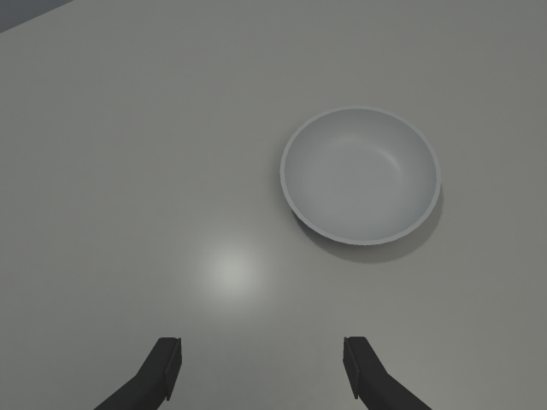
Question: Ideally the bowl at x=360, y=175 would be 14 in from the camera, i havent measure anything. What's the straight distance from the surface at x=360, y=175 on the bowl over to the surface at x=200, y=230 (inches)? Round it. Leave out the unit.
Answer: 5

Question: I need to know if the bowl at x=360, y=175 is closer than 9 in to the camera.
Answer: No

